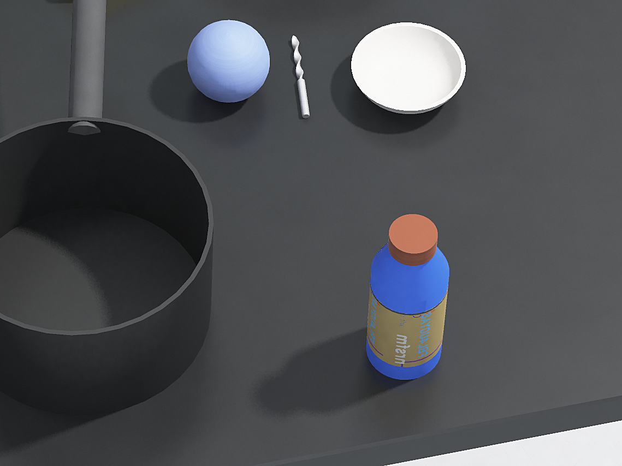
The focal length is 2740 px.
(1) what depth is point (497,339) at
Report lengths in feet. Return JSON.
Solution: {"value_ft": 5.9}
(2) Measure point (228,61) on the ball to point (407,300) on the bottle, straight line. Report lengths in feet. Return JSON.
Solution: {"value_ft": 0.8}
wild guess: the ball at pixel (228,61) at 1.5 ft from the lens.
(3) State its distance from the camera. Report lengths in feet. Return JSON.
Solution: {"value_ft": 6.1}
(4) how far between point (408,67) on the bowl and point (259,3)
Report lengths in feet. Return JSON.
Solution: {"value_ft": 0.4}
